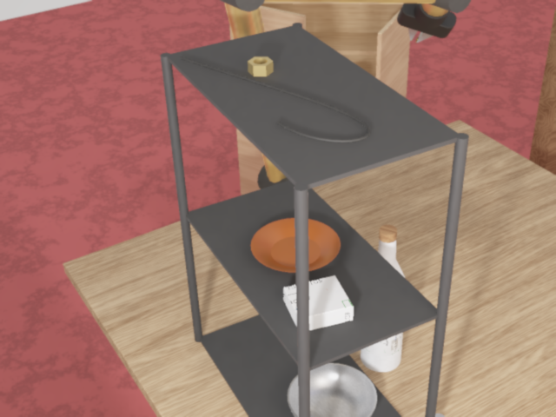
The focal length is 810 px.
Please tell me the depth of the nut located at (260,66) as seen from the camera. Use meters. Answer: 1.166 m
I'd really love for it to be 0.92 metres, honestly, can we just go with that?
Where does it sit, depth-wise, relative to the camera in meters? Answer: 1.166 m
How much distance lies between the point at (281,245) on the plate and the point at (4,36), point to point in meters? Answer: 4.374 m
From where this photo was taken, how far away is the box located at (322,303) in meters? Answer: 1.172 m
